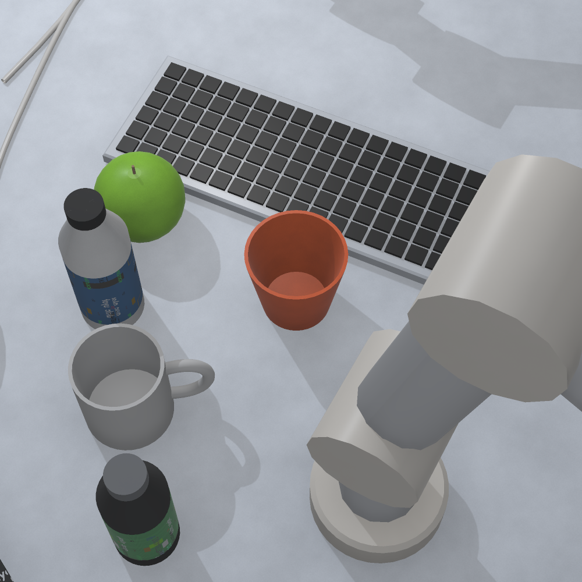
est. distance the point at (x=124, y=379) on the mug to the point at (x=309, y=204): 22.9cm.
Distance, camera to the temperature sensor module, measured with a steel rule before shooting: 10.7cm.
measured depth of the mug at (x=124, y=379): 96.9cm.
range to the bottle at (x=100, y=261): 89.7cm.
